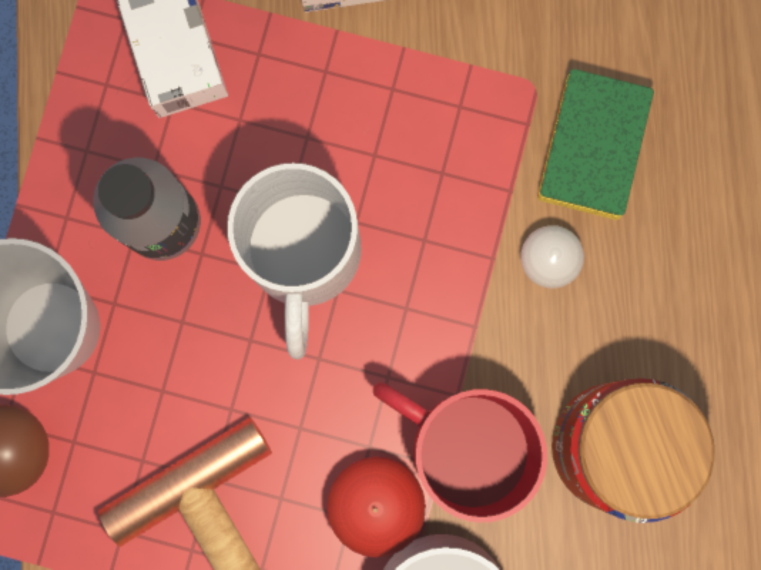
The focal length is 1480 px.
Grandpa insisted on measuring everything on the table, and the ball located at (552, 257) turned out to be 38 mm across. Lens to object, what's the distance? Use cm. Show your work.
Real size ≈ 3.8 cm (your figure)
Endpoints: (521, 263), (581, 251)
Size in pixels = √((581 - 521)² + (263 - 251)²) = 61 px
Distance from the camera = focal length × real size / size in pixels = 1480 × 3.8 / 61 = 92.2 cm
